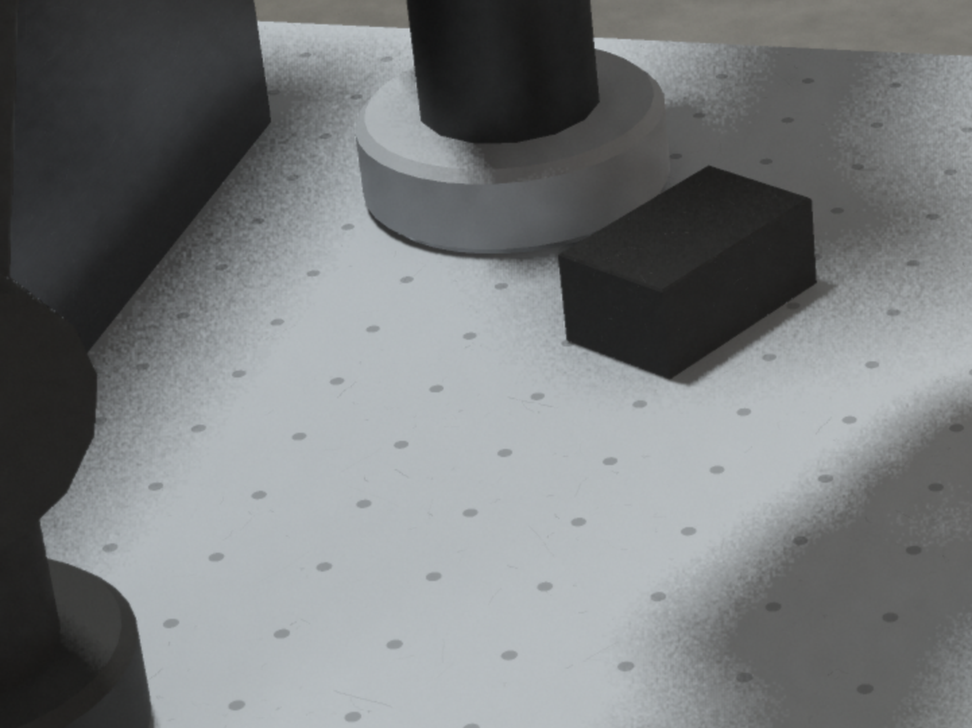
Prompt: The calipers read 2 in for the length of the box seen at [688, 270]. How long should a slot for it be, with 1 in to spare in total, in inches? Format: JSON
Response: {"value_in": 3}

